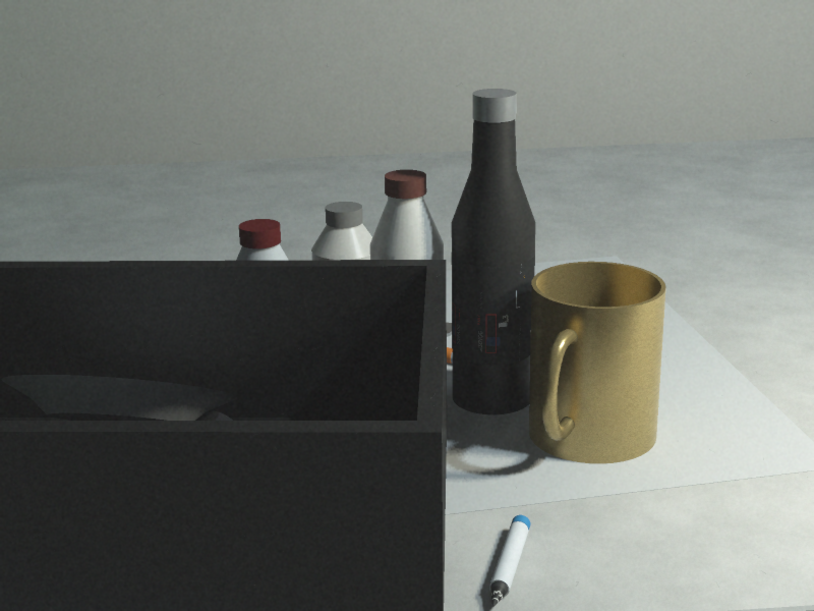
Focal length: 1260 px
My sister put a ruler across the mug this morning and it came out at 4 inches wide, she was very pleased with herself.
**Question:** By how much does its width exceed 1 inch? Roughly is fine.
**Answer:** Going by the figure you gave, it's 3 inches.

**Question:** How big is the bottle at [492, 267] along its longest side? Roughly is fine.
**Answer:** 11 inches end to end.

